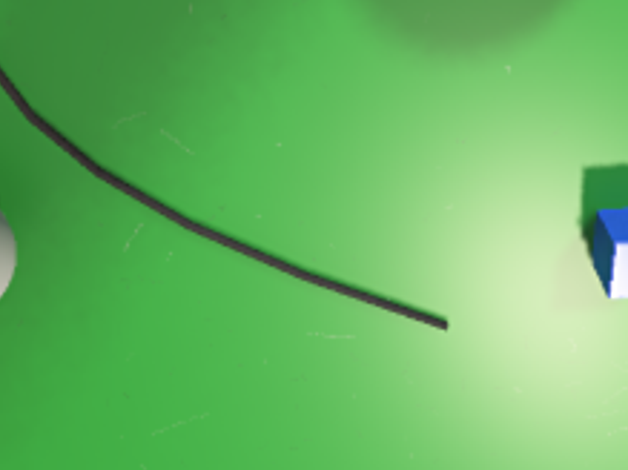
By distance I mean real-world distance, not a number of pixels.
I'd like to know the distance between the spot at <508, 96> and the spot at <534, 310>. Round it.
It's about 11 centimetres.

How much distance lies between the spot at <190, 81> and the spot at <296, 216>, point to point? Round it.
Just about 7 centimetres.

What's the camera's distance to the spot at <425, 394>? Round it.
The camera is 47 centimetres from the spot at <425, 394>.

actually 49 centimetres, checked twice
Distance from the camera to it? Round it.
The camera is 49 centimetres from the spot at <425, 394>.

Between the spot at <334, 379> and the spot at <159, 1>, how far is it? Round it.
21 centimetres

